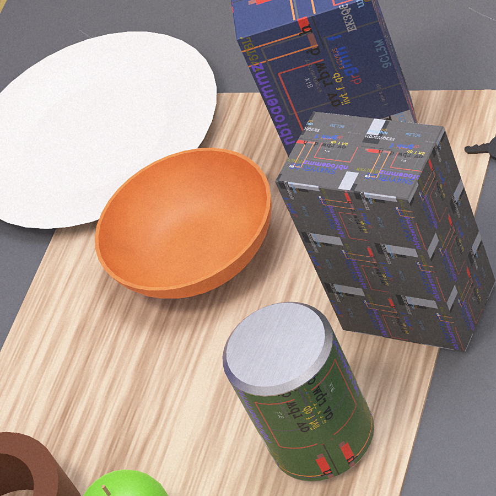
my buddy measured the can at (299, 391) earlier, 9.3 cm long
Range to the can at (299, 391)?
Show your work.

True span = 9.3 cm, as given
Edge pixels: (258, 309), (340, 474)
Span in the image = √((340 − 258)² + (474 − 309)²) = 184 px
Focal length ≈ 1660 px
Depth = focal length × true span ÷ span in the image = 1660 × 9.3 ÷ 184 = 83.9 cm
